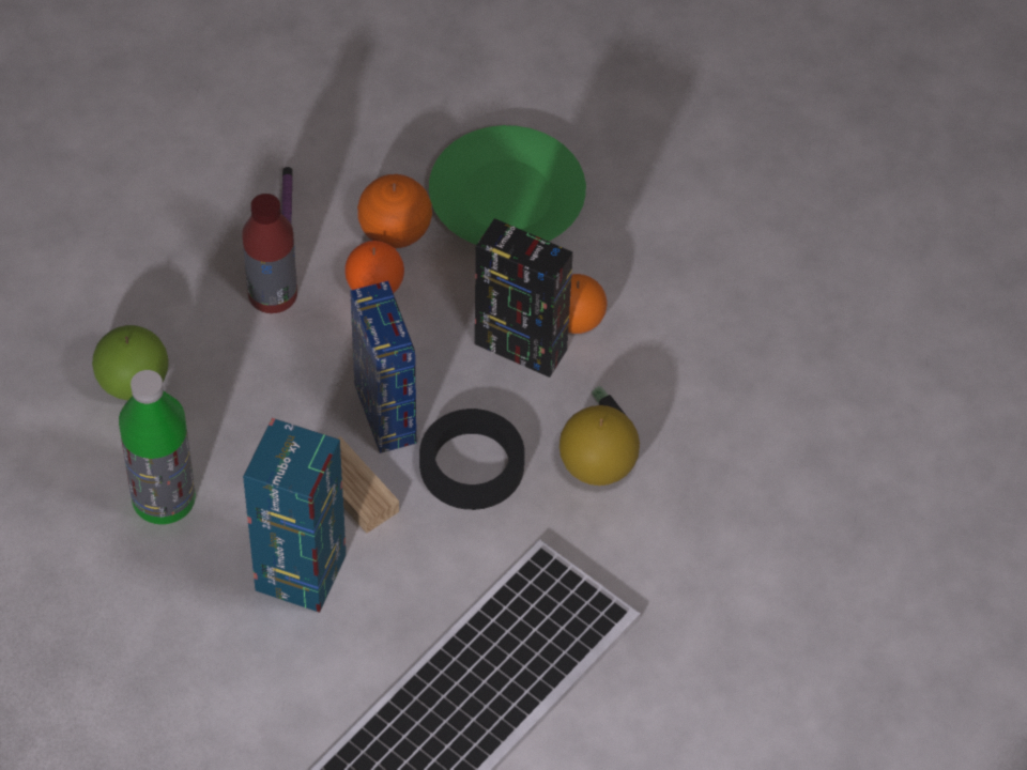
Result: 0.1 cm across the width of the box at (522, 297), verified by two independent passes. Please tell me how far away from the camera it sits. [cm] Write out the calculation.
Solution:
0.1 cm can't be right, so I'll go by the picture.
True size: about 9.9 cm
Opposite edges: (475, 295), (569, 300)
Apparent size = sqrt((569 - 475)^2 + (300 - 295)^2) = 94 px
Focal length: about 2980 px
Depth = focal length * true size / apparent size = 2980 * 9.9 / 94 = 313.9 cm
